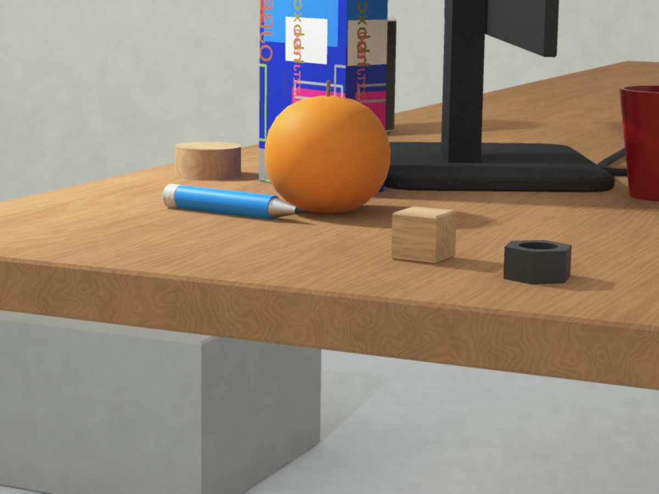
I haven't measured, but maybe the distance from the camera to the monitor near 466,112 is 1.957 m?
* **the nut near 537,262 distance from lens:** 0.817 m
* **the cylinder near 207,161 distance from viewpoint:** 1.172 m
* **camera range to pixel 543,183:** 1.14 m
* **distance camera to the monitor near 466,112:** 1.212 m
